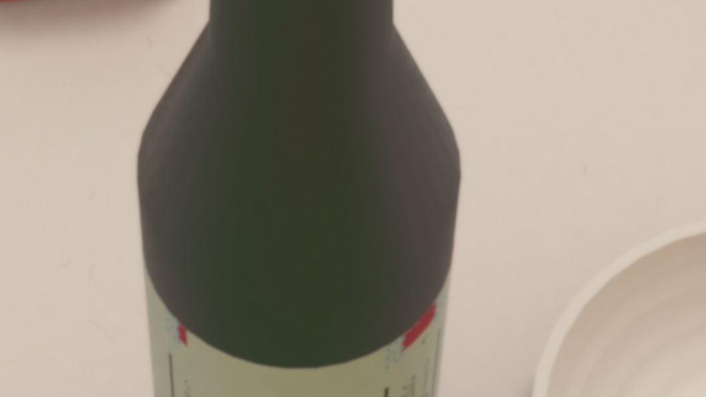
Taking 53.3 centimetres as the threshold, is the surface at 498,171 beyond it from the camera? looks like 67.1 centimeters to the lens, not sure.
Yes.
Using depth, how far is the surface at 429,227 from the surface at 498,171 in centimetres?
18.1 centimetres.
